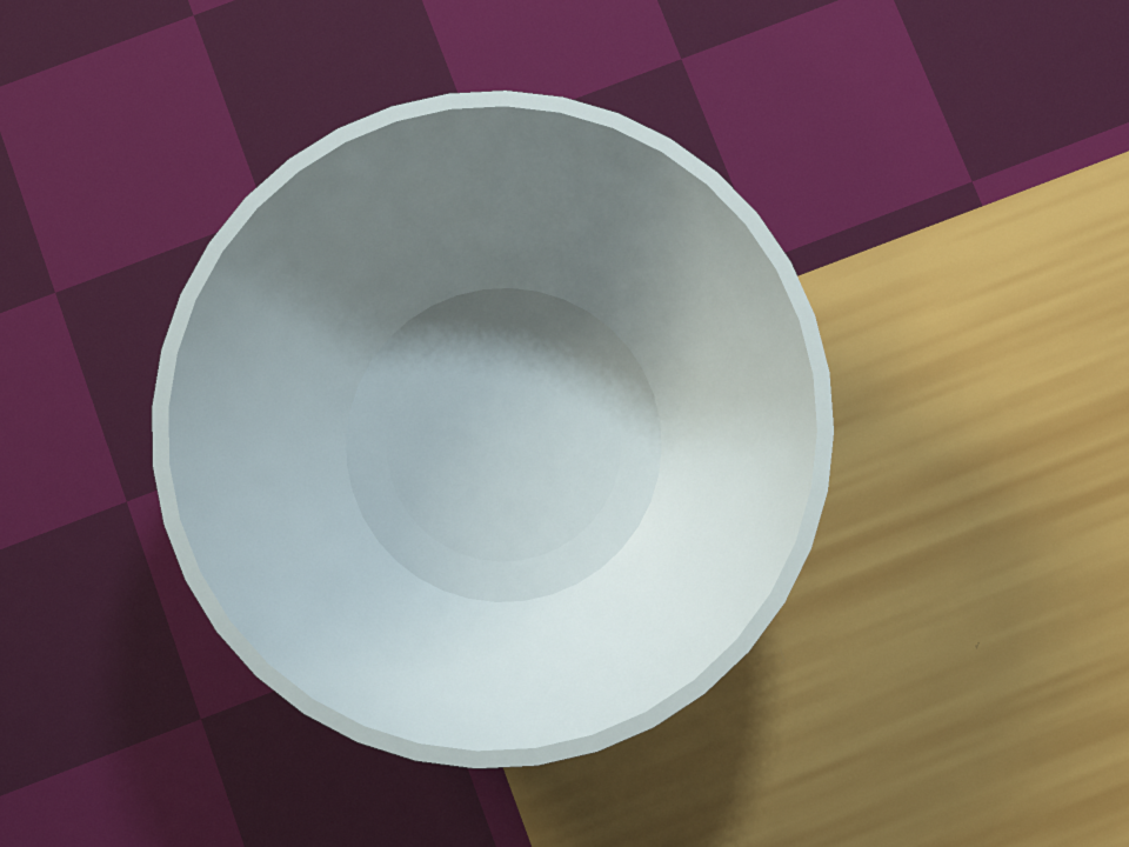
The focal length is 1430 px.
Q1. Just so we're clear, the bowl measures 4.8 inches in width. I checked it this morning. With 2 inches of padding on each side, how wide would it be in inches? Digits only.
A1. 8.8

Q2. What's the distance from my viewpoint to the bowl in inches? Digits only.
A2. 11.7

